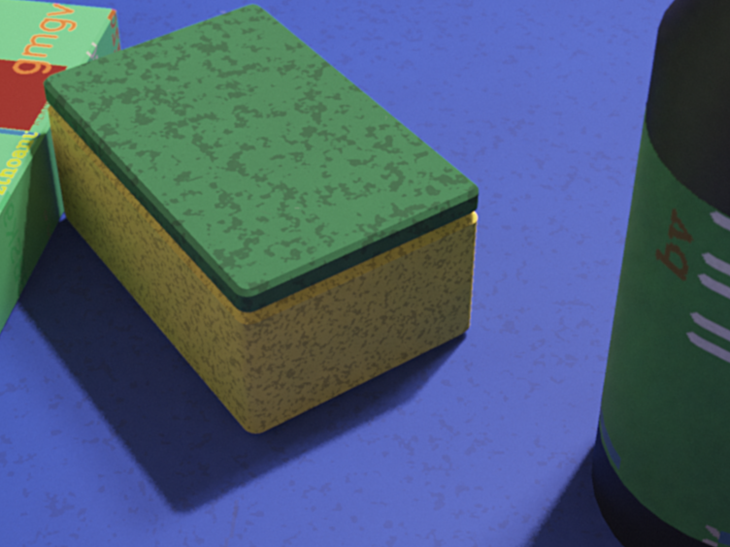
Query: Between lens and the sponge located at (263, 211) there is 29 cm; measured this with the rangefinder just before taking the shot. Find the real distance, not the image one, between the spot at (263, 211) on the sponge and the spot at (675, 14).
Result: ~9.5 cm
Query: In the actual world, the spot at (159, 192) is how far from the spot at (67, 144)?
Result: ~4.1 cm
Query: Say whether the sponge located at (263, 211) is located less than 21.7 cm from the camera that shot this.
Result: nope
